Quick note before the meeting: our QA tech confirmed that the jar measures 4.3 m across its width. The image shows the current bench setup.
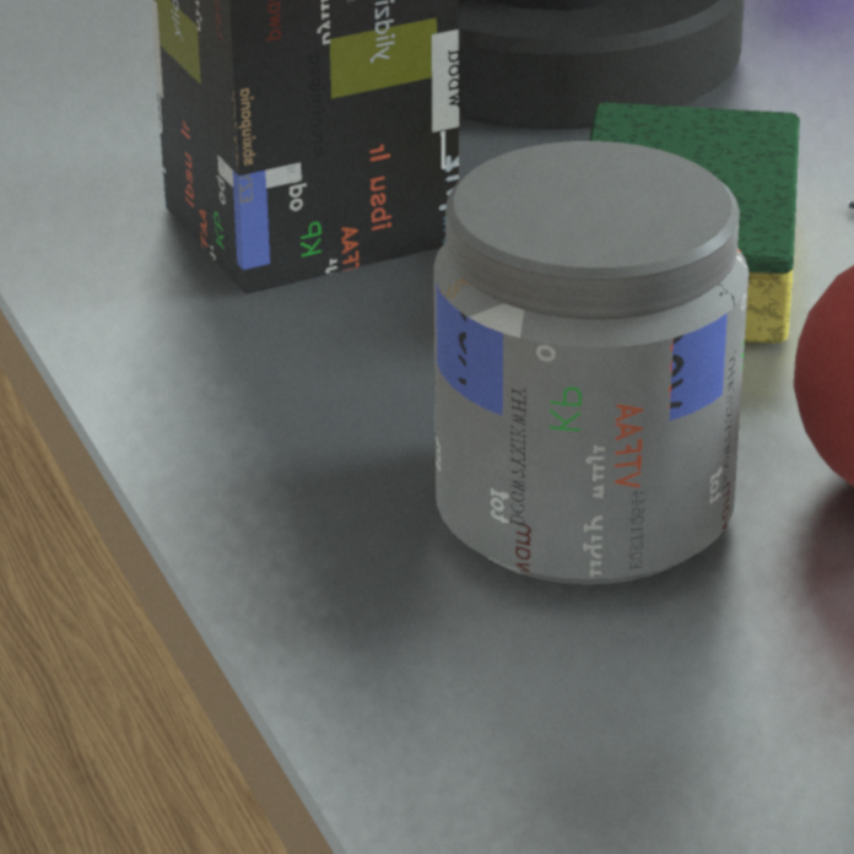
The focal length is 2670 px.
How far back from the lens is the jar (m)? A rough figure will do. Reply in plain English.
That's 0.68 m.
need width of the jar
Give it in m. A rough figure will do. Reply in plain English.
It looks closer to 0.08 m, so I'd double-check that 4.3 m.
